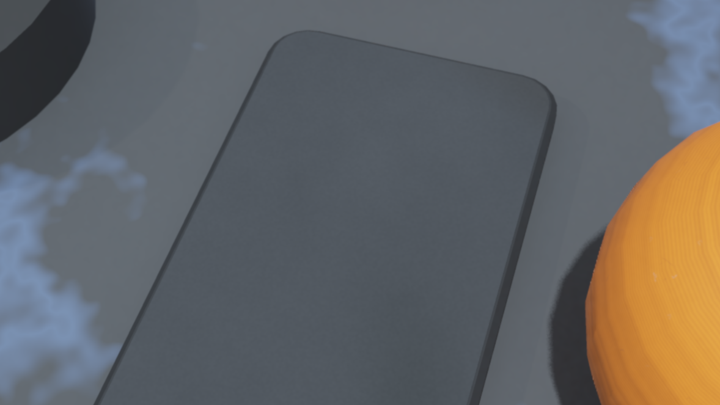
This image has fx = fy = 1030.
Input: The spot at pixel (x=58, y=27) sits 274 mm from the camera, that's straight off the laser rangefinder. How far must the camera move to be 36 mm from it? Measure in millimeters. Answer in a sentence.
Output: It works out to 238 mm.
